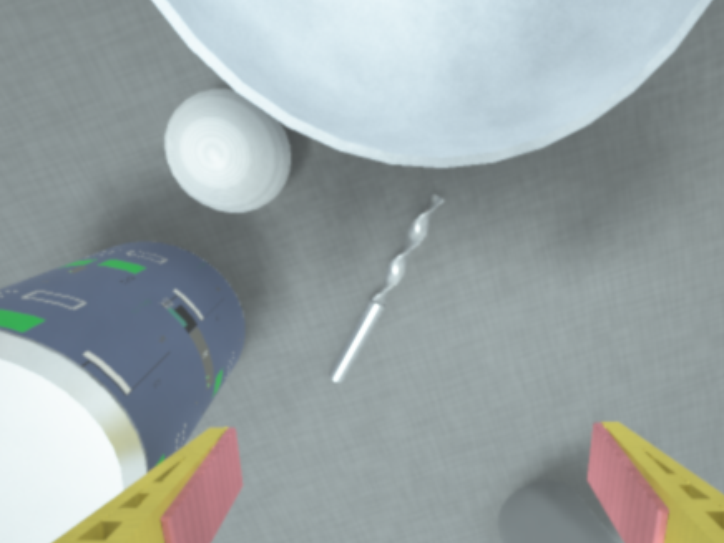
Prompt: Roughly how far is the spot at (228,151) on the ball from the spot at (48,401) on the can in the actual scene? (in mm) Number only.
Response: 91

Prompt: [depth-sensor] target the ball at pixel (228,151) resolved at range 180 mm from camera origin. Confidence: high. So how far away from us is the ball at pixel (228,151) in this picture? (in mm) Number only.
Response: 180

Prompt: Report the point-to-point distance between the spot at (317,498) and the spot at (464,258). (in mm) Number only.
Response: 162

